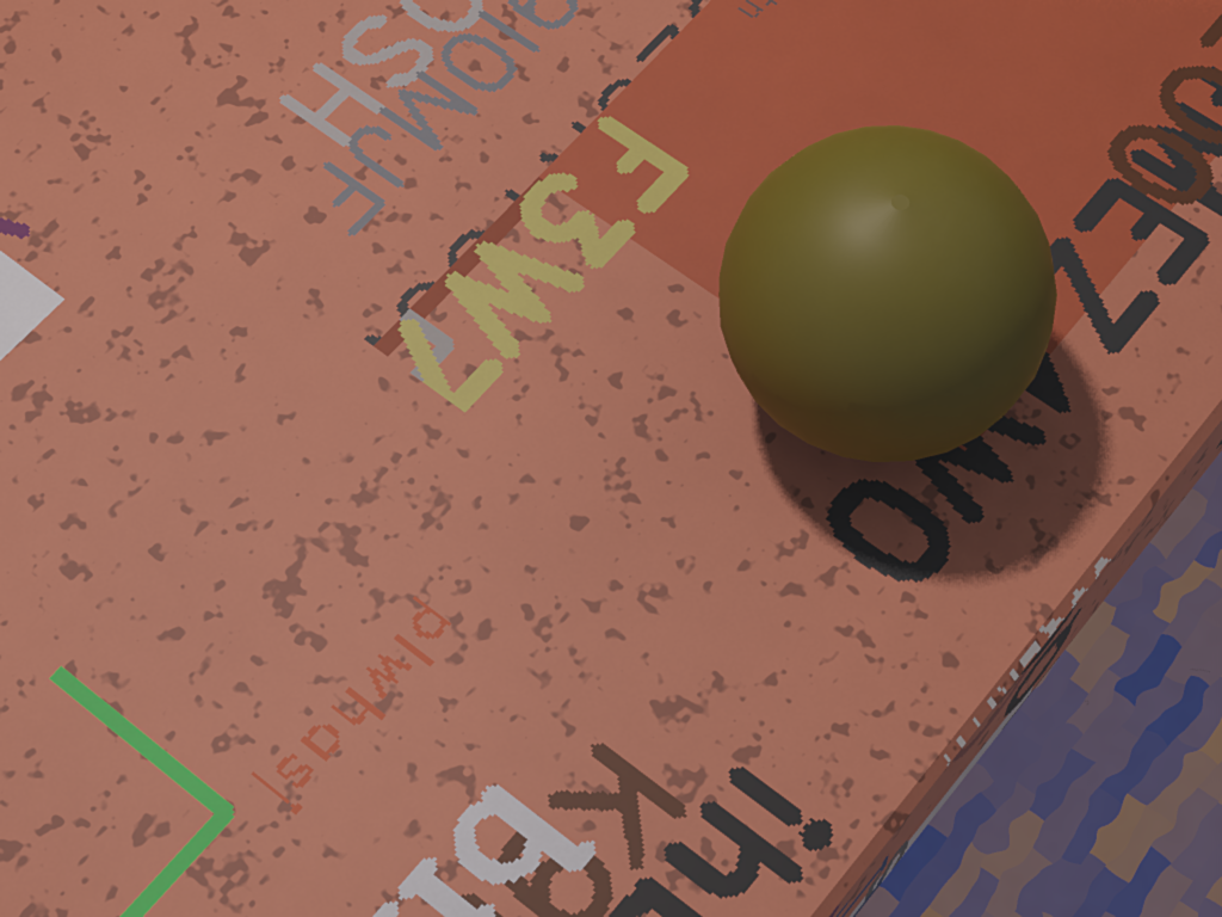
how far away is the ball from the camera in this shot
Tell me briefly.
The range from the camera to the ball is 397 millimetres.

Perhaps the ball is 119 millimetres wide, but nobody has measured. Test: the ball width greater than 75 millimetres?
nope

